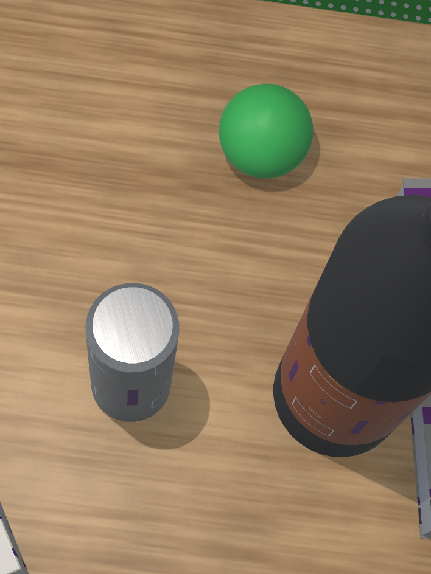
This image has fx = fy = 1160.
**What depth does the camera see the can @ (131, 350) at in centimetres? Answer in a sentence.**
I'd say 65cm.

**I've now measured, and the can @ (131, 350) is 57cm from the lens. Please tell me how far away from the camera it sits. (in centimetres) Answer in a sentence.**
No need to estimate: it's 57cm.

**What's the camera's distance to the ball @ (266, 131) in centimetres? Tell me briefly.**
69cm.

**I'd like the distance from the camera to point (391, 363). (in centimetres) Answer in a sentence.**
The camera is 50cm from point (391, 363).

